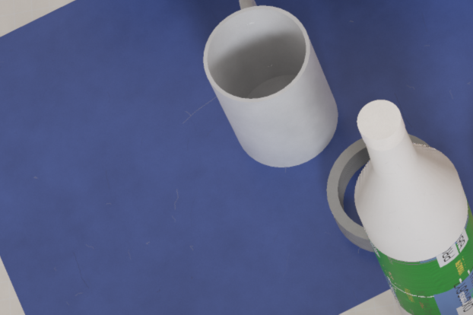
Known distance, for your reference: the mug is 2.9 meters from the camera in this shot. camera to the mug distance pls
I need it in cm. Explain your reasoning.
Distance = 290.0 cm (given)
So the depth is 290.0 cm.
